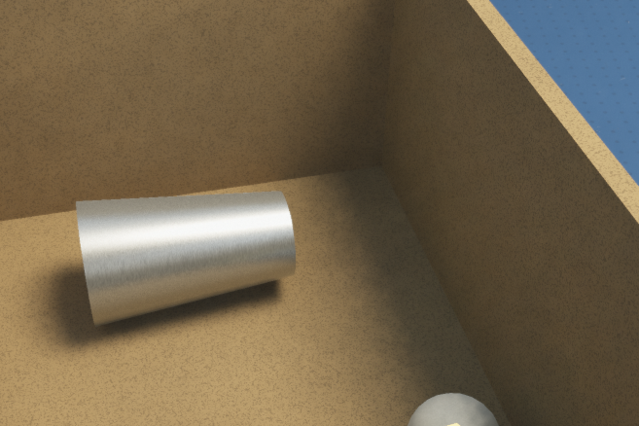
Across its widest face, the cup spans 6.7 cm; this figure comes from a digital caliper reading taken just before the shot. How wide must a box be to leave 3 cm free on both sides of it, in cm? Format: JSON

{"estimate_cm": 12.7}

